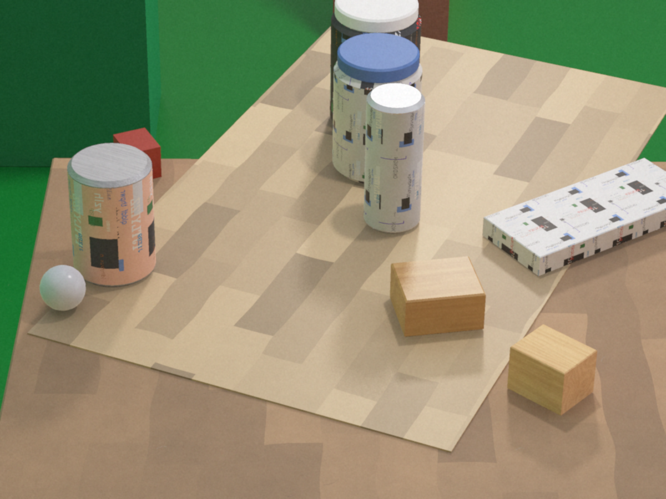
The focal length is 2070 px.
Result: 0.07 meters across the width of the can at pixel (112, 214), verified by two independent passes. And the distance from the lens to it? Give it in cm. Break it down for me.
Real span ≈ 7.0 cm, as given
Edge pixels: (70, 217), (153, 212)
Span in the image = √((153 − 70)² + (217 − 212)²) = 83 px
Distance = focal length × real span ÷ span in the image = 2070 × 7.0 ÷ 83 = 174.6 cm
